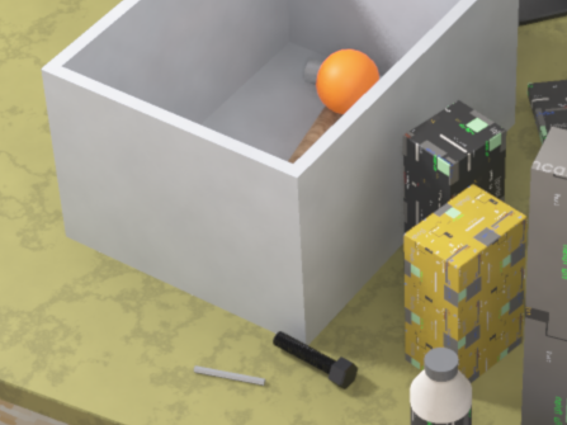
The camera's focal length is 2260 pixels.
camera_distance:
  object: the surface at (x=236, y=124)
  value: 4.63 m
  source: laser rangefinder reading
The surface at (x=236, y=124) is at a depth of 4.63 m.
